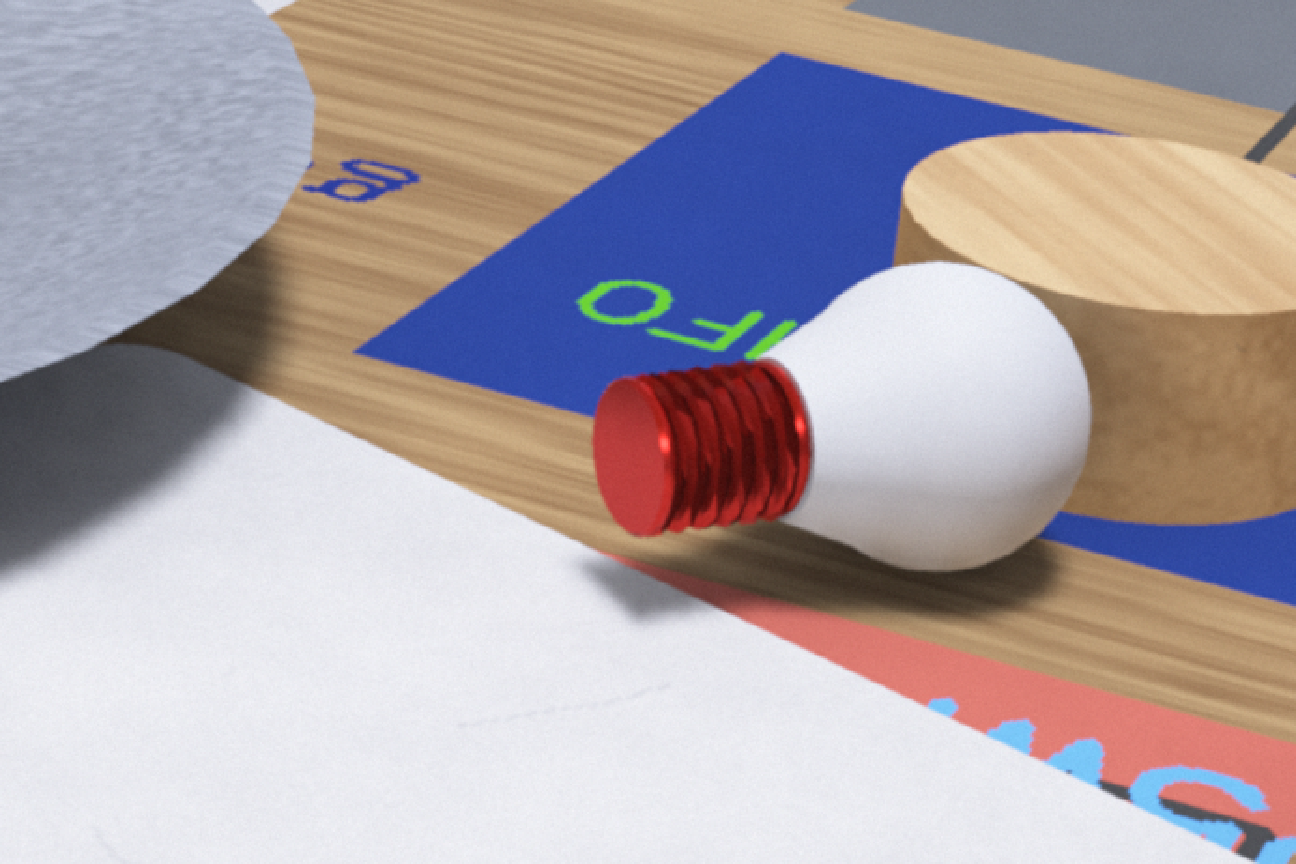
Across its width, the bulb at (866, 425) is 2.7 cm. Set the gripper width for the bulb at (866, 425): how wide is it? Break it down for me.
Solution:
Actual size ≈ 2.7 cm, as given
There's nothing to calculate: the width is 2.7 cm.
